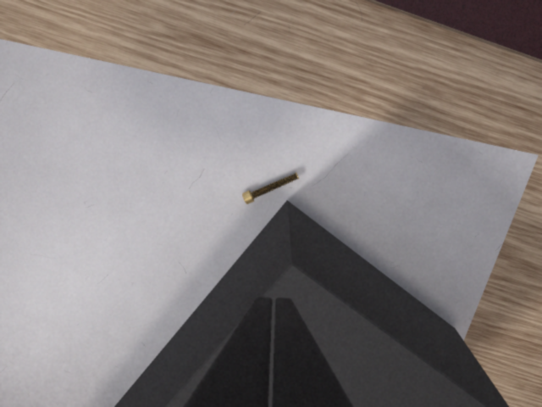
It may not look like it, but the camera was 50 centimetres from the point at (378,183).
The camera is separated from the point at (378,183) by 50 centimetres.
